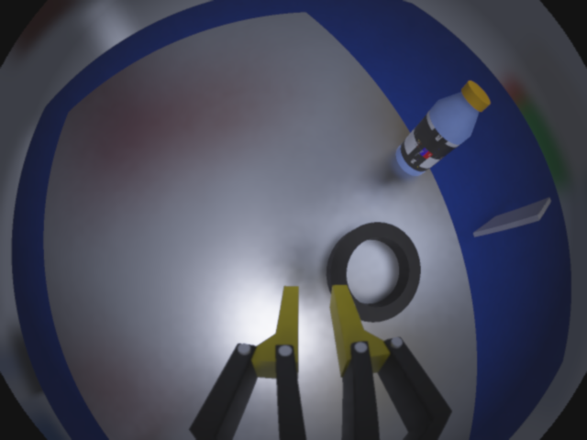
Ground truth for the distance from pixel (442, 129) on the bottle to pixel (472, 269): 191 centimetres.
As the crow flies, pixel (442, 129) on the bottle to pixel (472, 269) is 191 centimetres.
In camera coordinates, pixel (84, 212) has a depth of 29 centimetres.
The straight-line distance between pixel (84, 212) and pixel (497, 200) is 302 centimetres.
